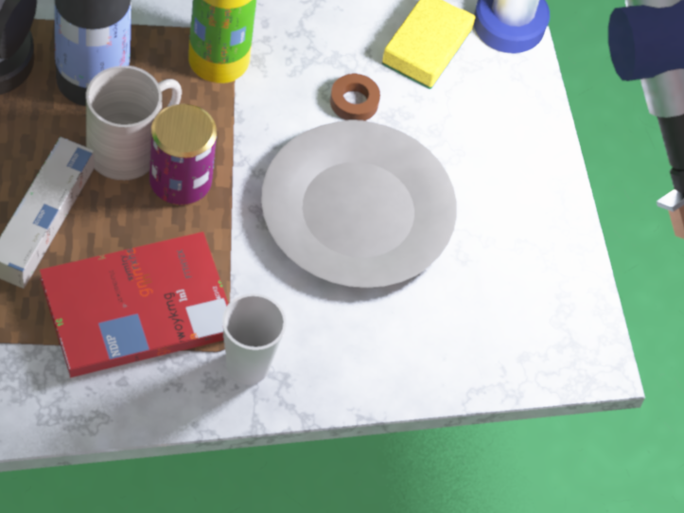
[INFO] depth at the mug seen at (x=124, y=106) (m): 2.47
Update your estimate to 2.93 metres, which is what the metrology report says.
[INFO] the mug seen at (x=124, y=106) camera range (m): 2.93
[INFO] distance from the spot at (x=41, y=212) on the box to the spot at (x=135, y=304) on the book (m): 0.18
